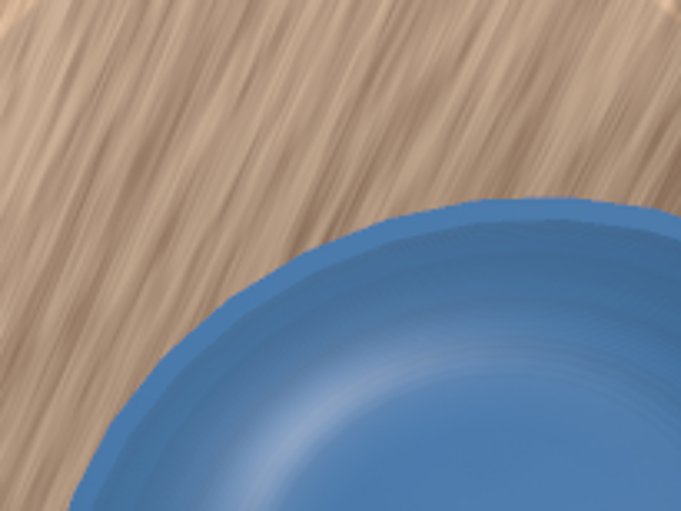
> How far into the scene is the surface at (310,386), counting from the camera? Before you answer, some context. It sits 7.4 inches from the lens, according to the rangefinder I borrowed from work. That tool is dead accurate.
7.4 inches
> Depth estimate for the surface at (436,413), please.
Around 7.6 inches
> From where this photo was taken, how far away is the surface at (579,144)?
Around 7.5 inches
